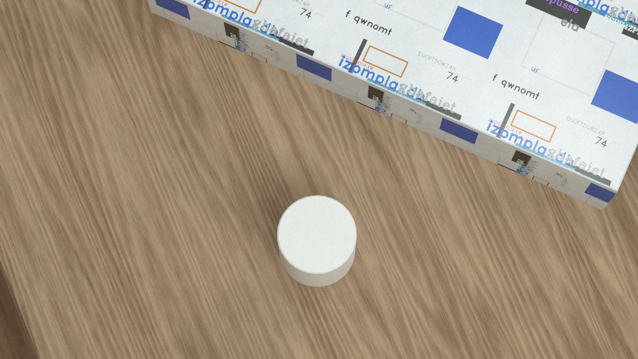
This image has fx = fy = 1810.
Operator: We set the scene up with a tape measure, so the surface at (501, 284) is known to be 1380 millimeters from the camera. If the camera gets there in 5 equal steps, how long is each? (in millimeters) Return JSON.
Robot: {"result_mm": 276}
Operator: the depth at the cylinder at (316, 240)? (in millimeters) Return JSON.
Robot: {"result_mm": 1320}
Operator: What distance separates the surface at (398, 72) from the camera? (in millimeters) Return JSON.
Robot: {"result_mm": 1337}
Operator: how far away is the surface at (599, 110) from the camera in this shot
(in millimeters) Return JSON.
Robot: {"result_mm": 1331}
